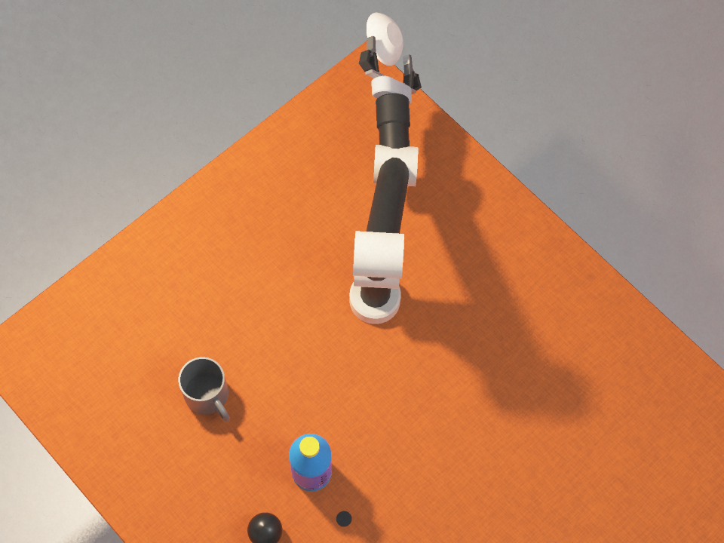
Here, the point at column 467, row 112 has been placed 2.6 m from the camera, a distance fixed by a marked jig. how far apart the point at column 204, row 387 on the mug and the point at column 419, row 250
0.35 m
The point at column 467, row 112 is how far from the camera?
2.6 m
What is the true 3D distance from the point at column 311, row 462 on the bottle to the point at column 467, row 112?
1.29 m
